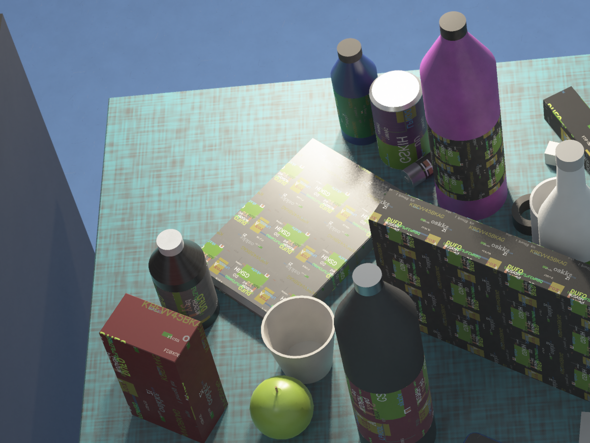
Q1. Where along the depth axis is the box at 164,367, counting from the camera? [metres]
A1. 2.07

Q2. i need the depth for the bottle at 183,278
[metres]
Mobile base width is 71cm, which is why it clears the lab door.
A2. 2.2

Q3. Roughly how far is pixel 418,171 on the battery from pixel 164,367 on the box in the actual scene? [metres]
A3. 0.46

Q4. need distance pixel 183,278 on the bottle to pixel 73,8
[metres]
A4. 1.79

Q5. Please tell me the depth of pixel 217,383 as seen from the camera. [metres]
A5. 2.17

